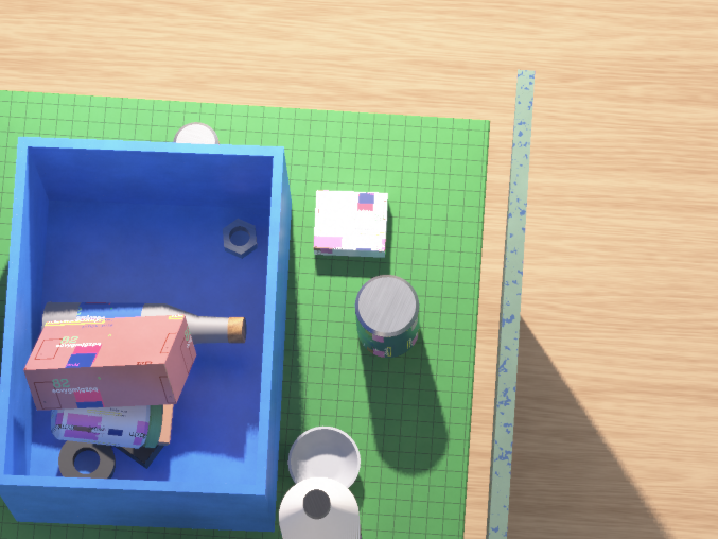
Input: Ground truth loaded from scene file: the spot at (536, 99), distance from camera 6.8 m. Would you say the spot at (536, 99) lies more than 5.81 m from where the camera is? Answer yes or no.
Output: yes
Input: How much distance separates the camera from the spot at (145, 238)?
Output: 5.44 m
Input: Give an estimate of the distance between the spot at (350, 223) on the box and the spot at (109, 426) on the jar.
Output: 0.53 m
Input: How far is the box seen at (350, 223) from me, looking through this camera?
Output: 5.41 m
